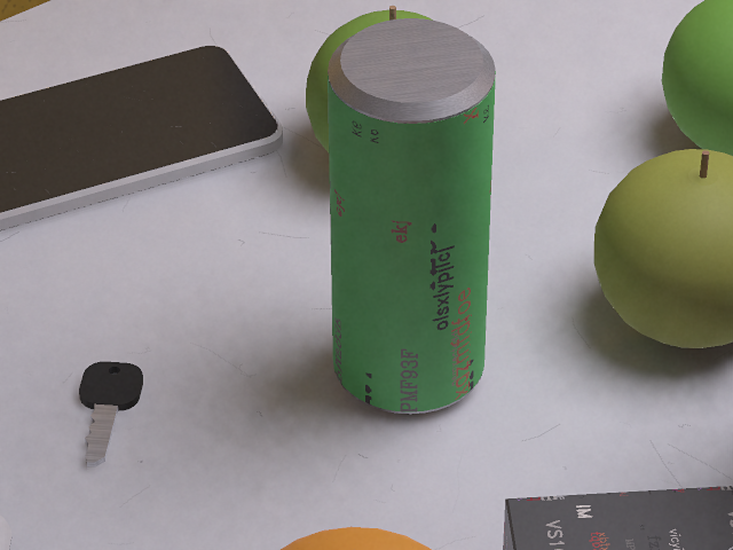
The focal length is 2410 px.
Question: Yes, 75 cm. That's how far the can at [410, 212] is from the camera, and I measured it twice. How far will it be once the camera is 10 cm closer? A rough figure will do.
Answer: That would be 65 cm.

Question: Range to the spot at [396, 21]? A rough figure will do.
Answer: The depth is 76 cm.

